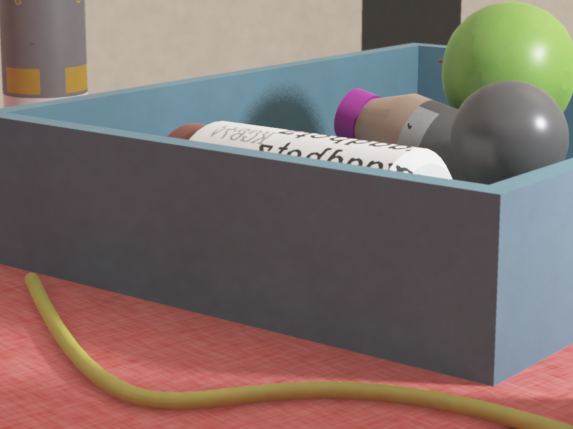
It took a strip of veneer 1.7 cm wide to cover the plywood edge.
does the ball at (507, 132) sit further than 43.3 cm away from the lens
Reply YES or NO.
YES
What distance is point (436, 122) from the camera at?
73.5 cm
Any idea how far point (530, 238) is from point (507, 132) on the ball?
12.2 cm
